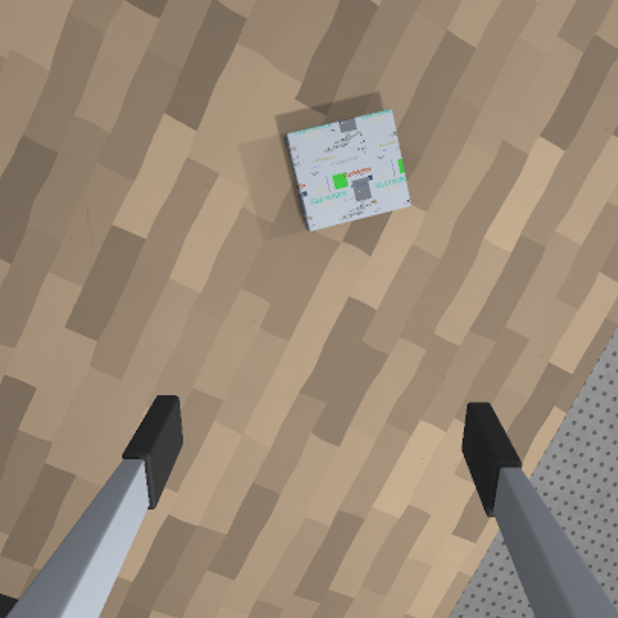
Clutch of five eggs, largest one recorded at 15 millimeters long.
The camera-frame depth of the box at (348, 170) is 401 millimeters.
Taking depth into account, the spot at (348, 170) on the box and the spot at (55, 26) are 231 millimeters apart.
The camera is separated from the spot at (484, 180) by 439 millimeters.
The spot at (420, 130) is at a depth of 426 millimeters.
